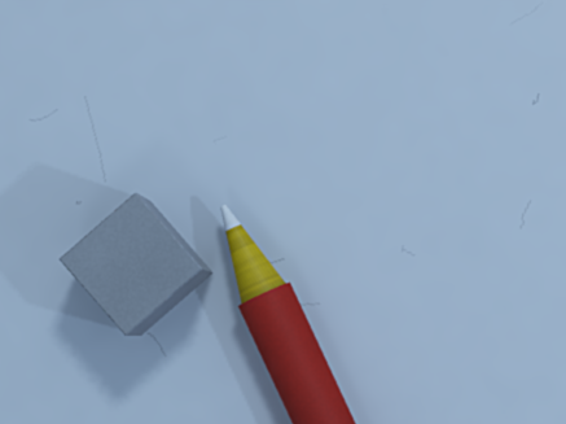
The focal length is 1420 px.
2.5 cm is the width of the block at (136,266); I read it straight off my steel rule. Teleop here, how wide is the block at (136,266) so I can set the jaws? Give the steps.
Physical size ≈ 2.5 cm (as stated)
No estimate is needed, so the answer is 2.5 cm.
